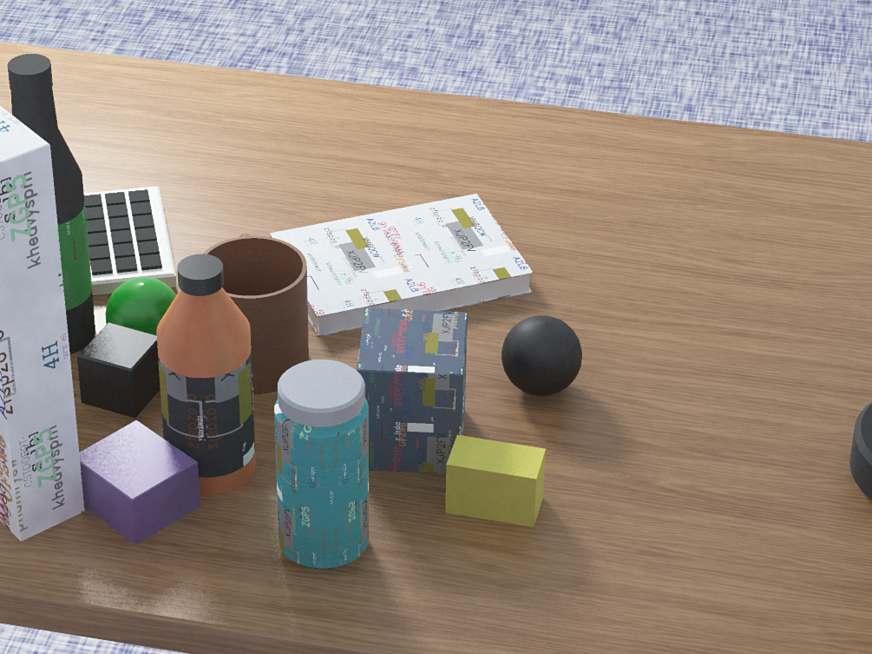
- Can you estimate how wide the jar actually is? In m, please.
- 0.06 m.
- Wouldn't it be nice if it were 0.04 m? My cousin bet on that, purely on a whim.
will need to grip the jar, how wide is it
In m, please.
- 0.06 m.
